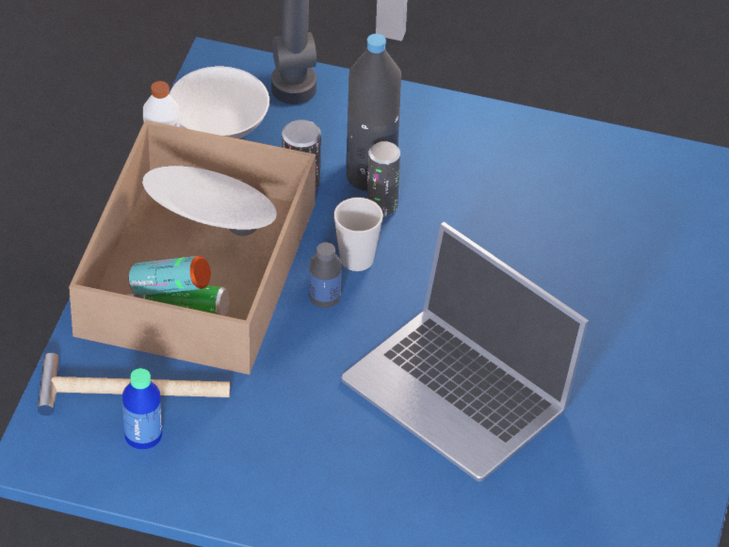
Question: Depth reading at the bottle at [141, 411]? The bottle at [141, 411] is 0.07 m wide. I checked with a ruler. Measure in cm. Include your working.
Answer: Real size ≈ 7.0 cm (from the question)
Opposite edges: (124, 409), (160, 408)
Size in pixels = √((160 − 124)² + (409 − 408)²) = 36 px
Focal length ≈ 2780 px
Distance = focal length × real size ÷ size in pixels = 2780 × 7.0 ÷ 36 = 540.6 cm
